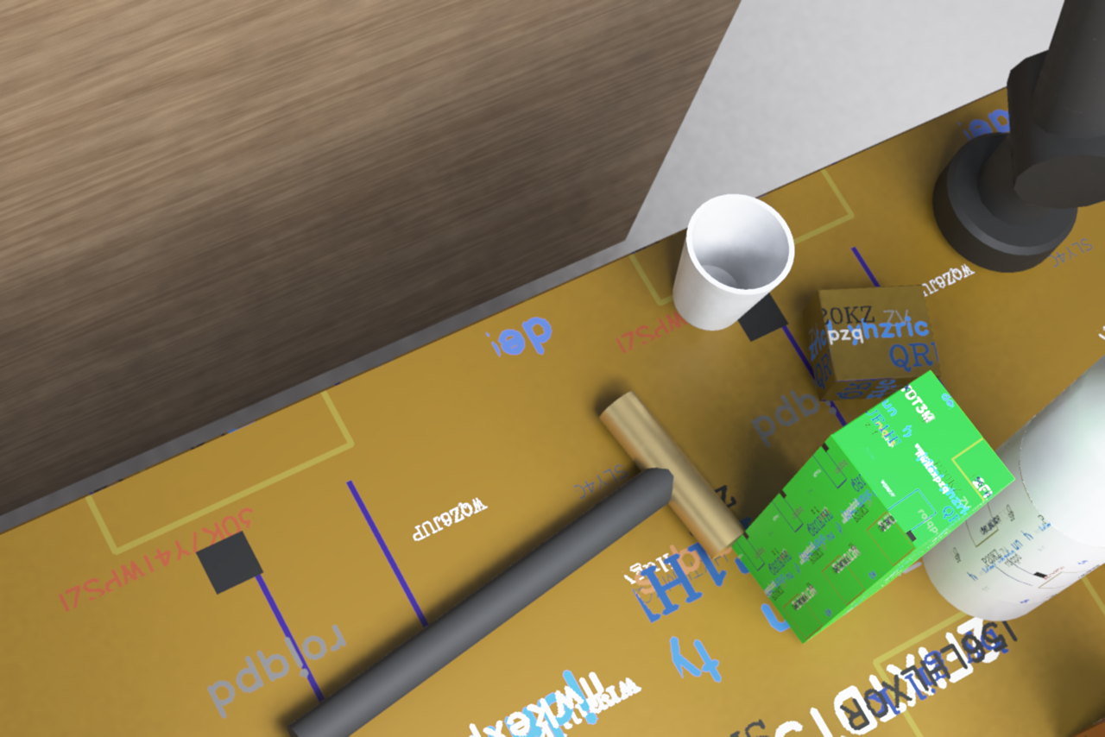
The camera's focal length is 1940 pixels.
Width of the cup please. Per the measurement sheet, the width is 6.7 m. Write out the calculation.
6.7 m can't be right, so I'll go by the picture.
Depth ≈ 117.1 cm
Opposite edges: (682, 251), (784, 277)
Apparent span = sqrt((784 - 682)^2 + (277 - 251)^2) = 105 px
Actual span = depth * apparent span / focal length = 117.1 * 105 / 1940 = 6.3 cm
